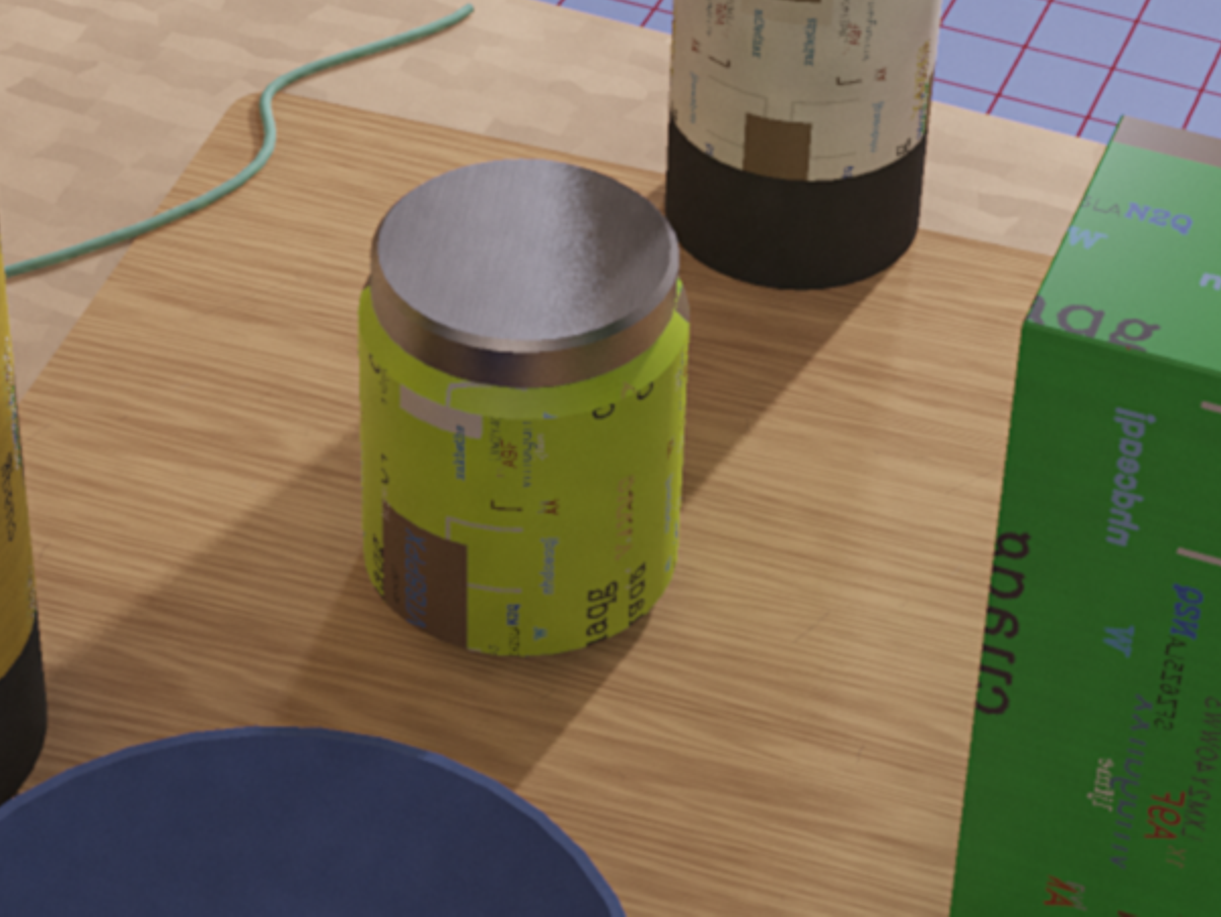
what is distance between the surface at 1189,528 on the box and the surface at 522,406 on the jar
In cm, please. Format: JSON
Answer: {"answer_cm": 19.4}
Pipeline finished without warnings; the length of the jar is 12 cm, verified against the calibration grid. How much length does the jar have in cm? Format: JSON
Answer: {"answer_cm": 12}
